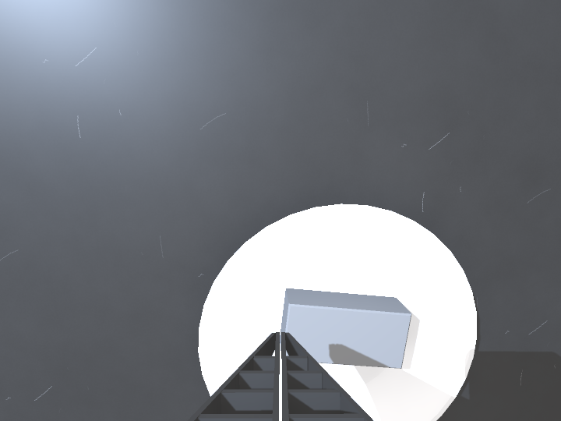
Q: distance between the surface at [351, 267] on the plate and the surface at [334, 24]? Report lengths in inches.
5.8
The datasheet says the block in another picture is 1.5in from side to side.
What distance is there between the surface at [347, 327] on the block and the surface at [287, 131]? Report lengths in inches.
4.8
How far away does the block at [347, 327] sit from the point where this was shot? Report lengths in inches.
7.7
